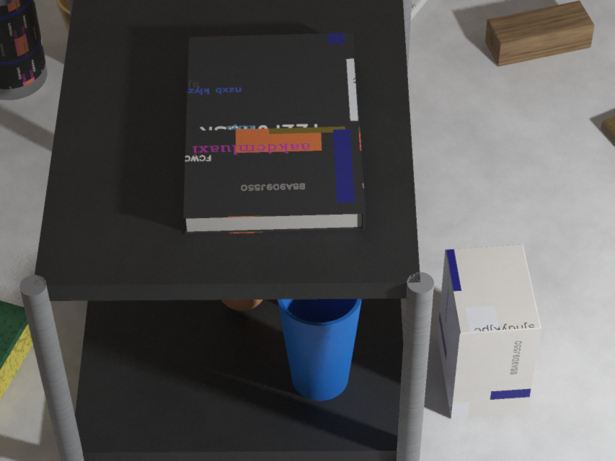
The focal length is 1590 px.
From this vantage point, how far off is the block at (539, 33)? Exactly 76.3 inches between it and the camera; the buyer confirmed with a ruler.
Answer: 76.3 inches
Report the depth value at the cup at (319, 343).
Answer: about 59.9 inches
